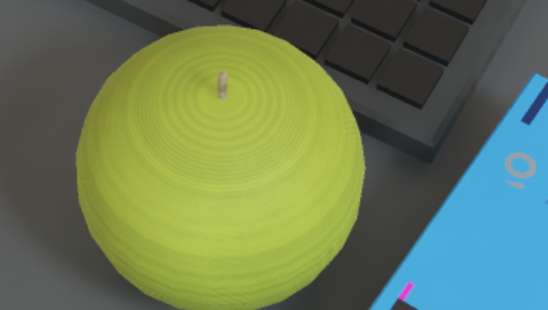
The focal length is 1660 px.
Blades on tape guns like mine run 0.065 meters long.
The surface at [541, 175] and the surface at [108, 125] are 0.13 meters apart.
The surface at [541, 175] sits 0.49 meters from the camera.
